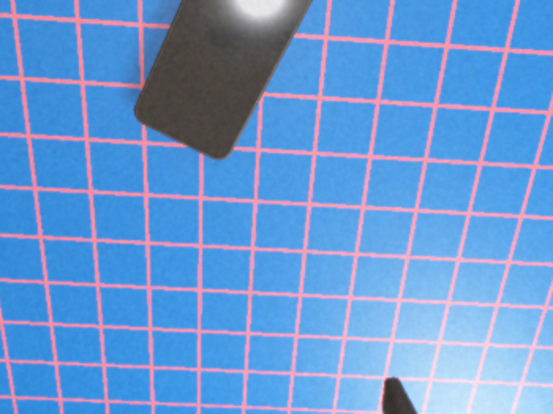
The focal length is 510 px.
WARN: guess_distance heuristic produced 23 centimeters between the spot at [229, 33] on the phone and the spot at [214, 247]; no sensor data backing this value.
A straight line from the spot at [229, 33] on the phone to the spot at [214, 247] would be 15 centimeters long.
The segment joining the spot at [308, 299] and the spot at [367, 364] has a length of 8 centimeters.
